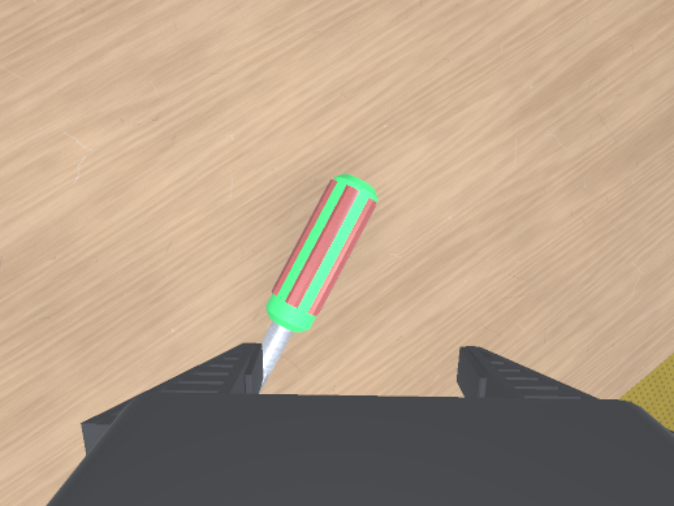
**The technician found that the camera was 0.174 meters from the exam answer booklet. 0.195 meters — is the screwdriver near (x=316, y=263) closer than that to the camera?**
yes

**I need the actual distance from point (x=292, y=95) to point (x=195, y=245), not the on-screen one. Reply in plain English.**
0.075 meters or so.

